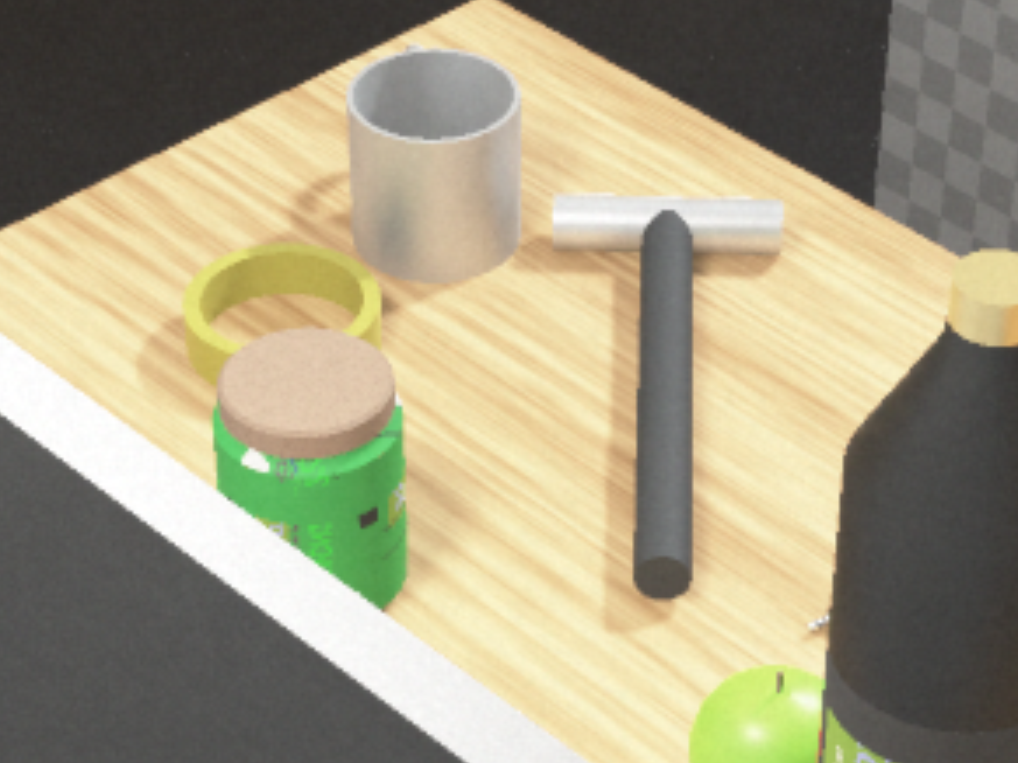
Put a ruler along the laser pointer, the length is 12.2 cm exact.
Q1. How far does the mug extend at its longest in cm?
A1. Approximately 11.4 cm.

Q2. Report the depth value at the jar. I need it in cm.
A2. Maybe 127 cm.

